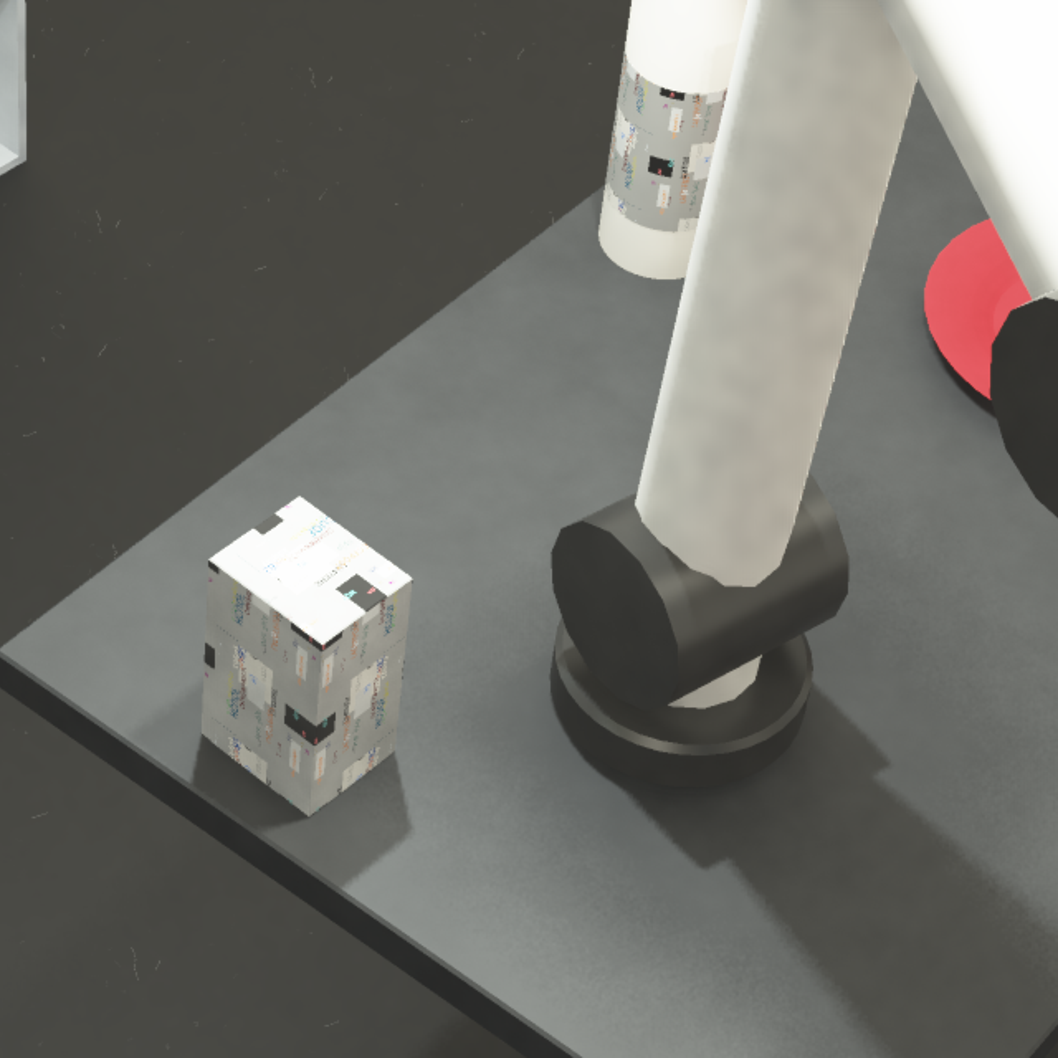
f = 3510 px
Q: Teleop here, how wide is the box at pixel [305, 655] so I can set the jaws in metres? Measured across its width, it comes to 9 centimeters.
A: 0.09 m
